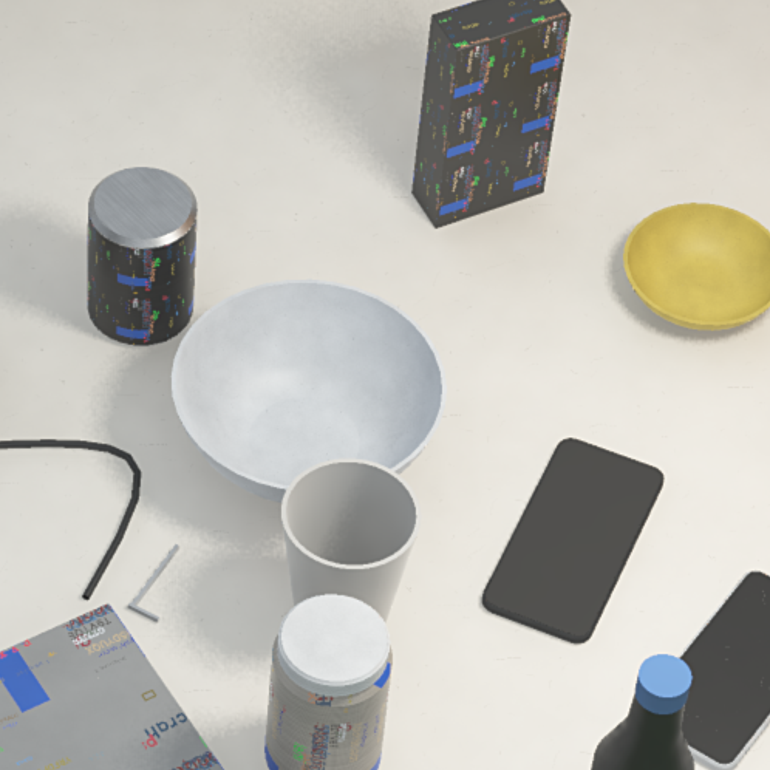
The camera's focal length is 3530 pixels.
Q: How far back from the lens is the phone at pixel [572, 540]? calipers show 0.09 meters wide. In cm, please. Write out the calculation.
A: Actual span ~ 9.0 cm, as given
Edges: (521, 515), (625, 564)
Span in the image = sqrt((625 - 521)**2 + (564 - 515)**2) = 115 px
Depth = focal length * actual span / span in the image = 3530 * 9.0 / 115 = 276.3 cm
